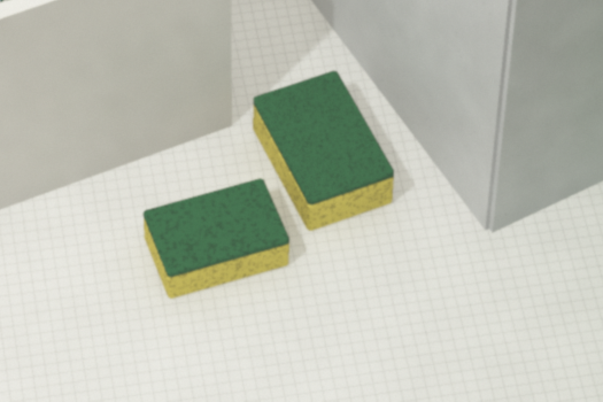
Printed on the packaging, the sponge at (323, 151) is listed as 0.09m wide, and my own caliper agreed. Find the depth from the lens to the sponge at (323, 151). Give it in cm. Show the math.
Physical size = 9.0 cm (given)
Edge pixels: (277, 174), (368, 125)
Size in the image = √((368 − 277)² + (174 − 125)²) = 103 px
Focal length ≈ 3020 px
Distance = focal length × physical size ÷ size in the image = 3020 × 9.0 ÷ 103 = 263.9 cm
